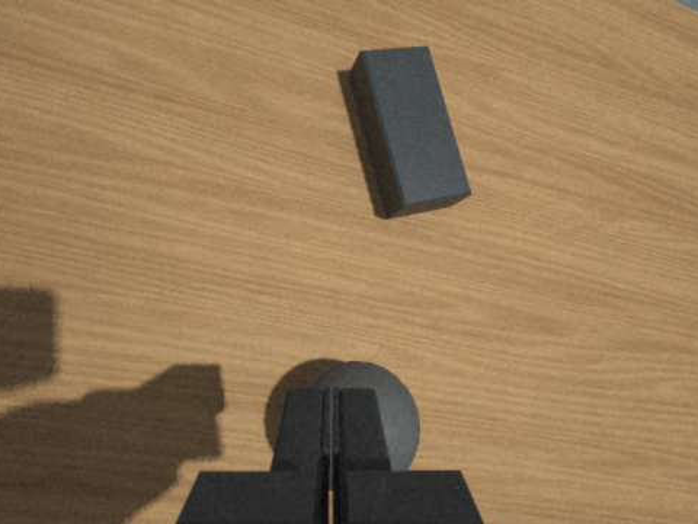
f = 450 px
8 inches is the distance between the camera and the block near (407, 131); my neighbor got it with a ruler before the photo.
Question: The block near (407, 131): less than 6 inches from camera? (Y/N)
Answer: N

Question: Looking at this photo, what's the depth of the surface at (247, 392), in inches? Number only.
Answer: 7

